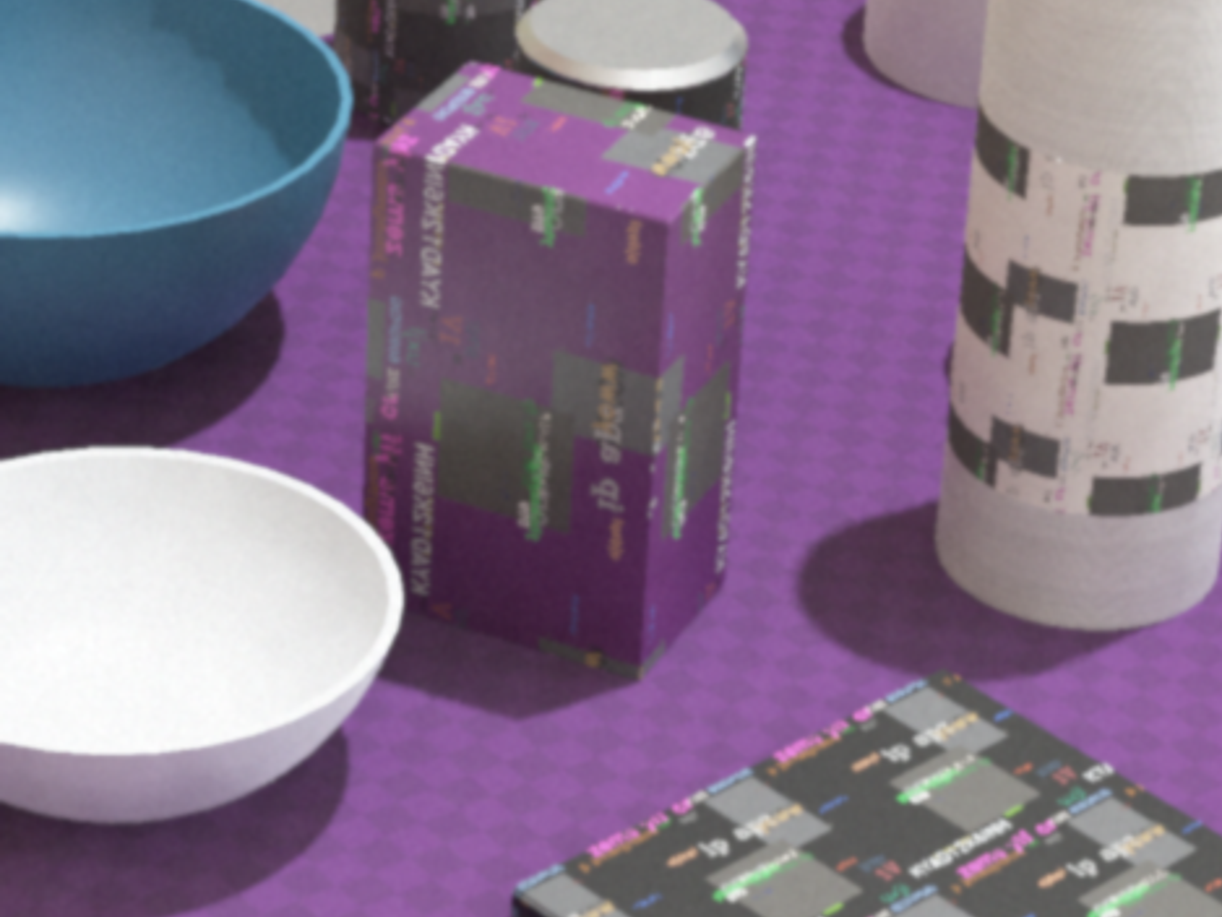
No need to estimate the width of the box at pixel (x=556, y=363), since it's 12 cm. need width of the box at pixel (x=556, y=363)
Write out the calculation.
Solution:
Actual size ≈ 12.0 cm (your figure)
Answer: 12.0 cm
